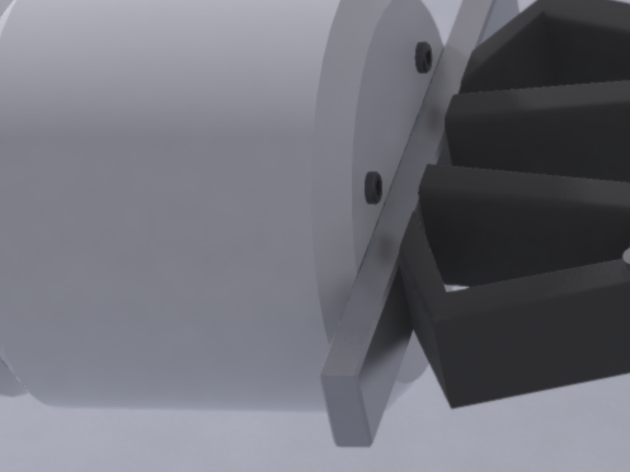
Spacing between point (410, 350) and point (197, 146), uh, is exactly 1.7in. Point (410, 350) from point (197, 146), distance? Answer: 1.7in
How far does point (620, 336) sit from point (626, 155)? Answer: Roughly 1.4in
